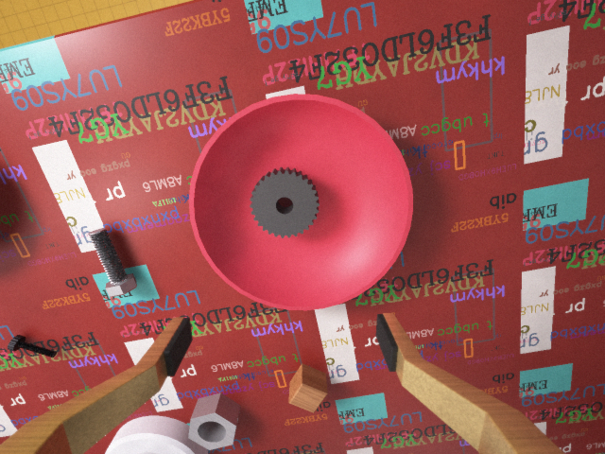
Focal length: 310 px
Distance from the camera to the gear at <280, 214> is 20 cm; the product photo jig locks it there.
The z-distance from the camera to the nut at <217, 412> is 26 cm.
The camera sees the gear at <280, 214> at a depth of 20 cm.
